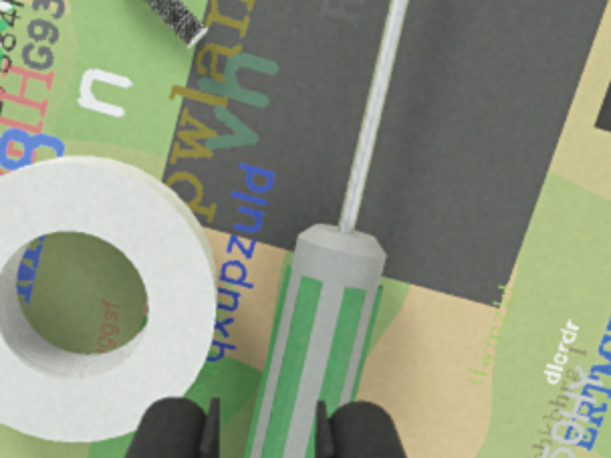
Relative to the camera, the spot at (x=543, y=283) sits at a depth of 19.9 cm.
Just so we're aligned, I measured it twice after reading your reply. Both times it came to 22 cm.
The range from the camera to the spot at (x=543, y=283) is 22 cm.
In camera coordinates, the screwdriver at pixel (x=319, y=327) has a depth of 19.4 cm.
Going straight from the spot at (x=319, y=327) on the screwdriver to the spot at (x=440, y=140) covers 5.7 cm.
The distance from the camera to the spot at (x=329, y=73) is 20.8 cm.
